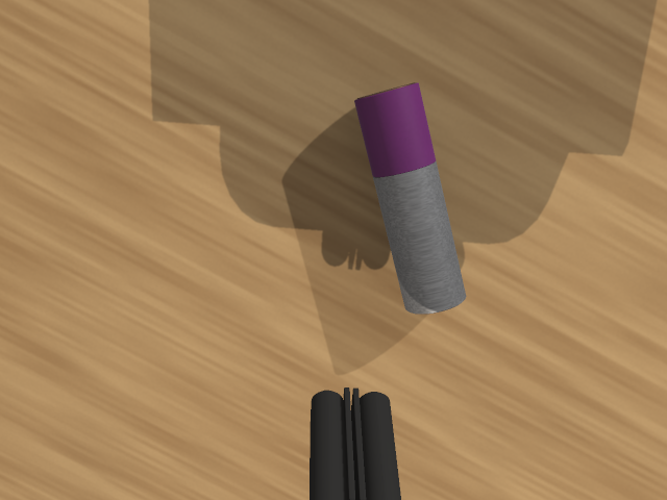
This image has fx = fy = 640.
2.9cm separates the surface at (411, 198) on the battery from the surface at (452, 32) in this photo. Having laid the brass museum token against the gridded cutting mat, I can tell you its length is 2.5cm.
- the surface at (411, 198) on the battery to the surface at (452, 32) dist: 2.9cm
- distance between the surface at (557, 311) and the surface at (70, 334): 9.1cm
